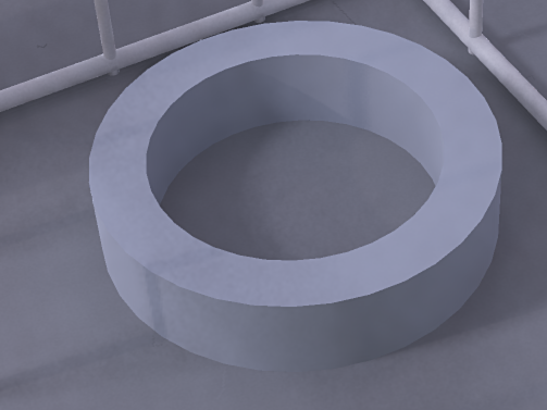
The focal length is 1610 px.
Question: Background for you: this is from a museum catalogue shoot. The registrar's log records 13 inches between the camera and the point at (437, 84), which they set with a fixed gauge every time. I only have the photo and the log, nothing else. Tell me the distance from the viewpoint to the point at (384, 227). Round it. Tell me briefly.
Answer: The camera is 13 inches from the point at (384, 227).

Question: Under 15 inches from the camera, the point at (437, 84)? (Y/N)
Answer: Y

